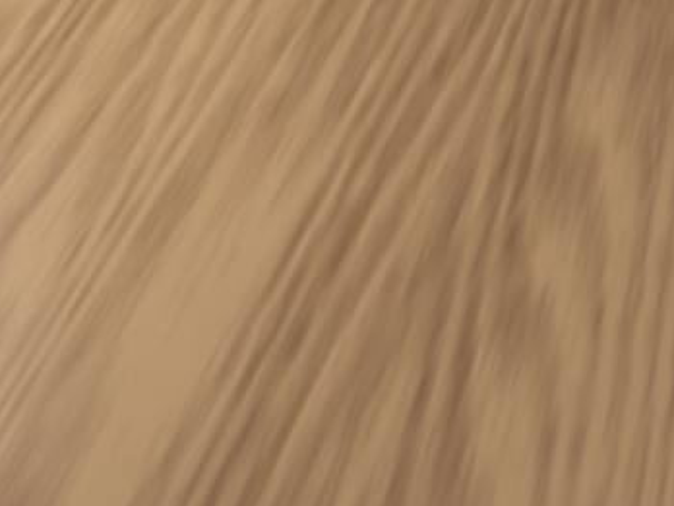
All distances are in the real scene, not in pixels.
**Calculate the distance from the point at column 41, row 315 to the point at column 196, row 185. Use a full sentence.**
The straight-line distance between the point at column 41, row 315 and the point at column 196, row 185 is 94 mm.

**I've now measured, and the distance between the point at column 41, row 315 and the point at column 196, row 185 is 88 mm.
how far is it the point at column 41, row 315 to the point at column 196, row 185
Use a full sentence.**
The distance from the point at column 41, row 315 to the point at column 196, row 185 is 88 mm.

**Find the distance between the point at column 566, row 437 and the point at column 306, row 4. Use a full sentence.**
The 3D distance between the point at column 566, row 437 and the point at column 306, row 4 comes to 237 mm.

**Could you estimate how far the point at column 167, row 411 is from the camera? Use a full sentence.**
The range from the camera to the point at column 167, row 411 is 379 mm.

